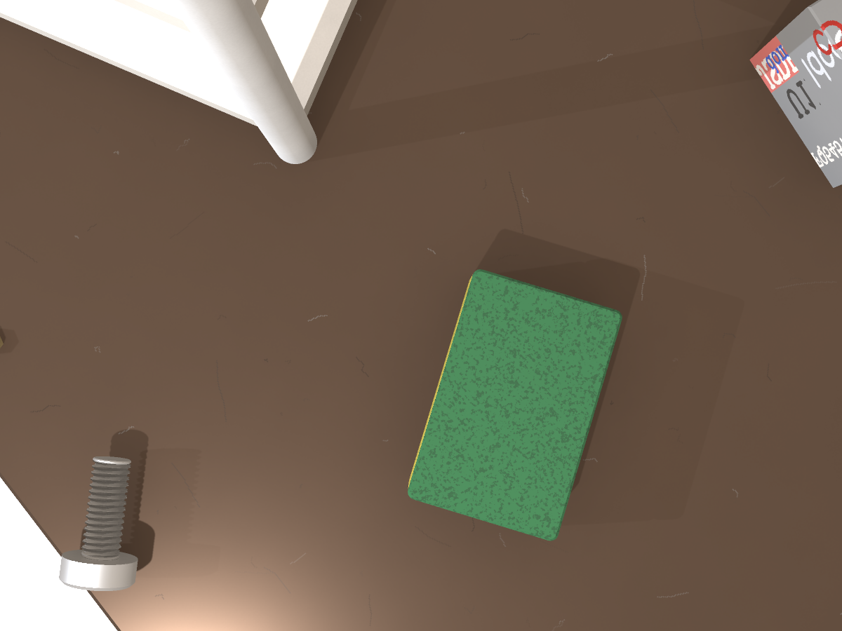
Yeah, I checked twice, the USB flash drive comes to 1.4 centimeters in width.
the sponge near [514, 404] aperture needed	6.2 centimeters
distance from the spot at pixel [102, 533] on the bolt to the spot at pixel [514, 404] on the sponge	17.6 centimeters
